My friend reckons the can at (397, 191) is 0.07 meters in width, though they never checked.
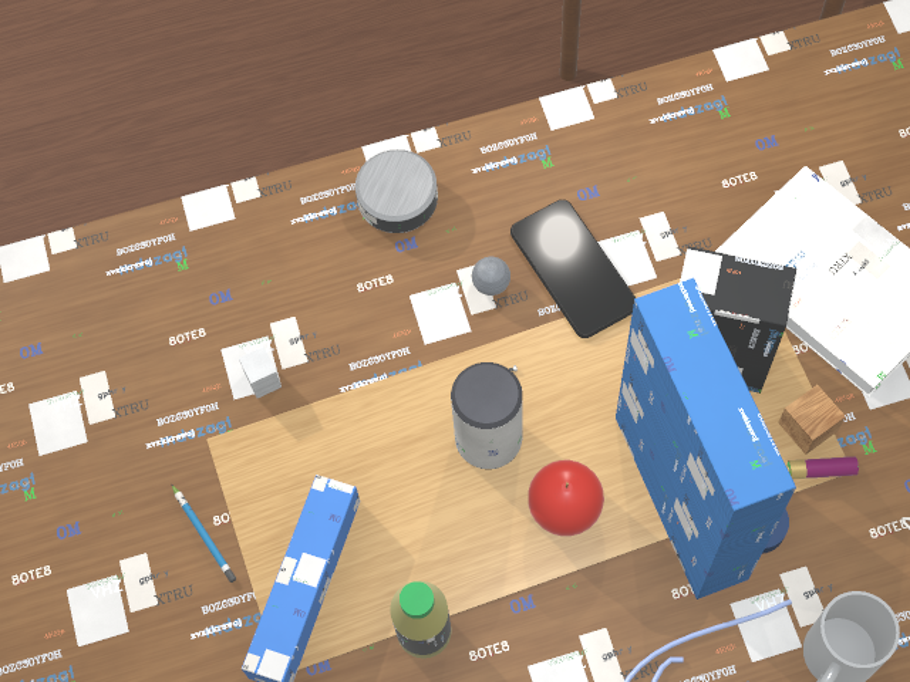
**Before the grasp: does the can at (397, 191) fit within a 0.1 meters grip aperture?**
Yes

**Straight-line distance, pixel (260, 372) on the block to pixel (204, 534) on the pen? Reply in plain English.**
Looks like 0.17 meters.

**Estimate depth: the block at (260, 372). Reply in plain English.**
Maybe 1.55 meters.

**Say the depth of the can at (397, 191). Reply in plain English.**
The depth is 1.64 meters.

